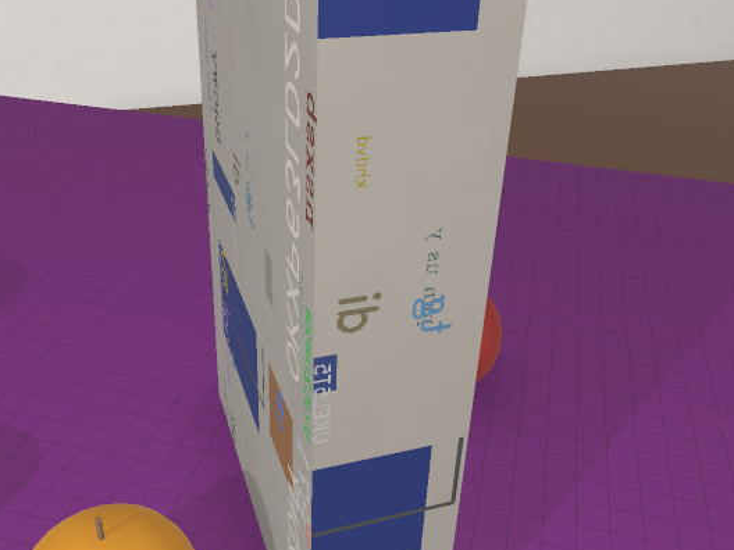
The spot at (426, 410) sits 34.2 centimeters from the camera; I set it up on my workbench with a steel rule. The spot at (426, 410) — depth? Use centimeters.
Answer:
34.2 centimetres
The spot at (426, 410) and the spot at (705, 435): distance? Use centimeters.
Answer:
33.3 centimetres
